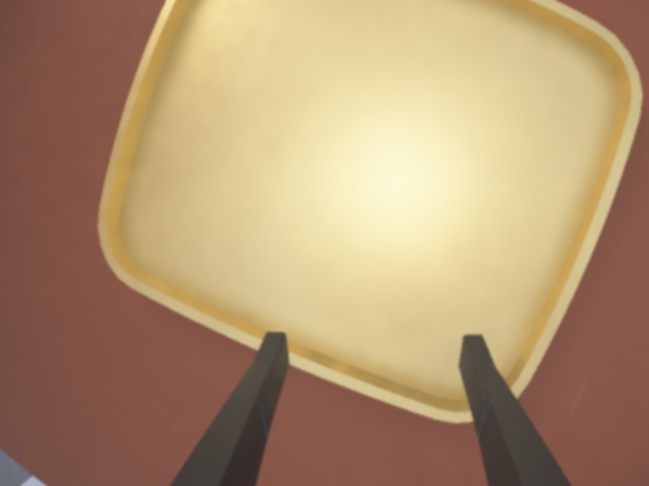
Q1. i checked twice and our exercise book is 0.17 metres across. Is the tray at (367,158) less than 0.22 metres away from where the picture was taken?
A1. yes

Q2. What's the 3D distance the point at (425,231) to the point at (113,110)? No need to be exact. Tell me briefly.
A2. The 3D distance between the point at (425,231) and the point at (113,110) comes to 0.2 metres.

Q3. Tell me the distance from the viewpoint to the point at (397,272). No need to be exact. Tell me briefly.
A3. The distance from the camera to the point at (397,272) is 0.18 metres.

